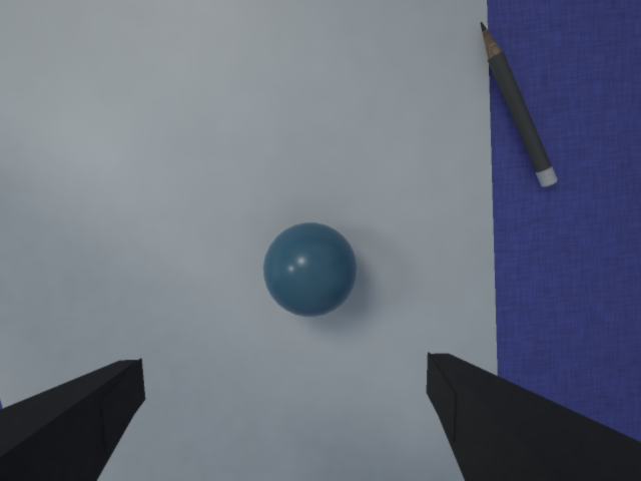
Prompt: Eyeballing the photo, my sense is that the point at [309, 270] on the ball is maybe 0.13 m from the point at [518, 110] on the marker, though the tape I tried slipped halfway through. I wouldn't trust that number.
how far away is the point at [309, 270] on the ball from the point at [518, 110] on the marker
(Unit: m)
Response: 0.188 m

